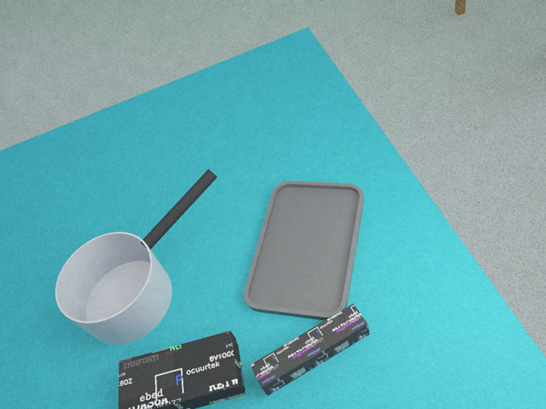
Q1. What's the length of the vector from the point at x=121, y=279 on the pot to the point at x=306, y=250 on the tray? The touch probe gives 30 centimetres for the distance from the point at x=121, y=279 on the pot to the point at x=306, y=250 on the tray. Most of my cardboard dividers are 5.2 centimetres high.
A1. 30 centimetres, as you mentioned.

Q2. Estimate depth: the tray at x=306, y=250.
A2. The depth is 78.8 centimetres.

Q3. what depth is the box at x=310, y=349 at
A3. That's 66 centimetres.

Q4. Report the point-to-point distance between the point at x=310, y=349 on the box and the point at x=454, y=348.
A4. Straight line: 18.2 centimetres.

